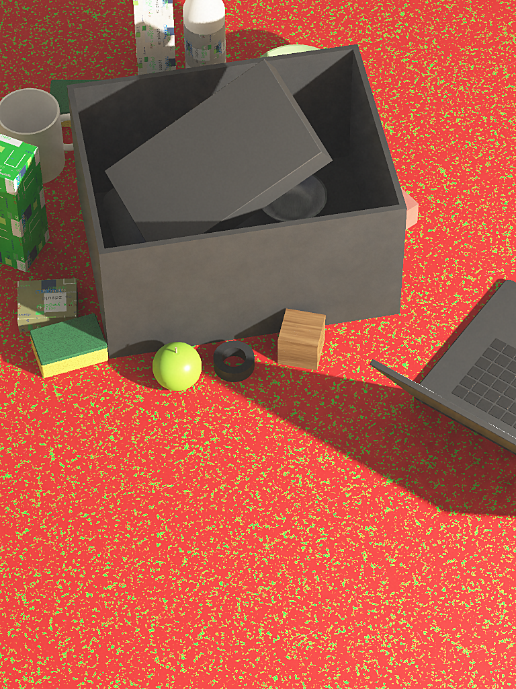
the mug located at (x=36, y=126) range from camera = 3.29 m.
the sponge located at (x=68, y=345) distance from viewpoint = 3.04 m.
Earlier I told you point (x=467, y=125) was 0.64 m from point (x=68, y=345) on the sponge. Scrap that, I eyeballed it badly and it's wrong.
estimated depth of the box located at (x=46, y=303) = 3.09 m.
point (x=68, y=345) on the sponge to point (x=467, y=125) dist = 0.7 m.
